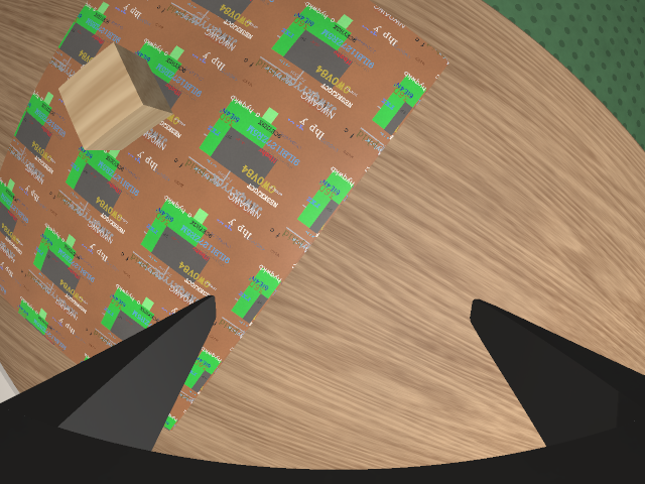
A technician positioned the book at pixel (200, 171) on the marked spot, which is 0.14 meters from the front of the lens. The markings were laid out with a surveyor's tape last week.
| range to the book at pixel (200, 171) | 0.14 meters. |
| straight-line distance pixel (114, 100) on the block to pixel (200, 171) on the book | 0.046 meters. |
